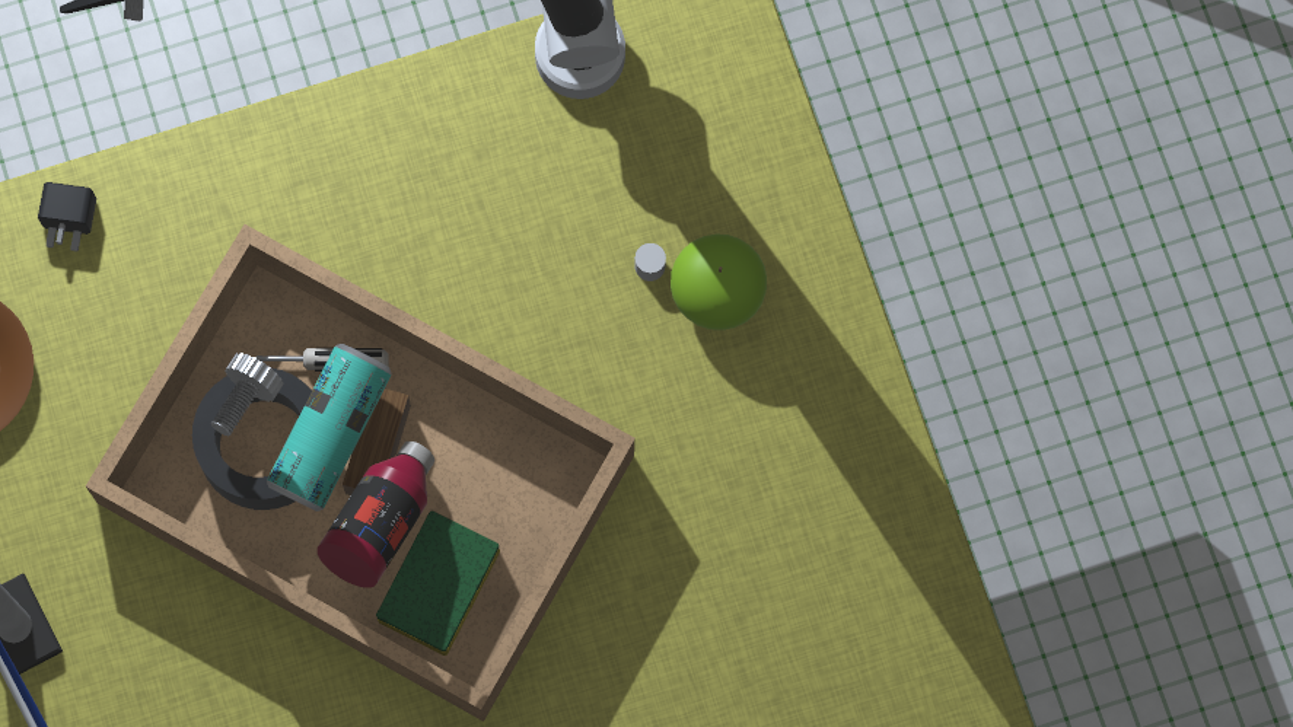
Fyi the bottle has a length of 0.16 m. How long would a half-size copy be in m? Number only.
0.08

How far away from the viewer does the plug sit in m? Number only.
3.9

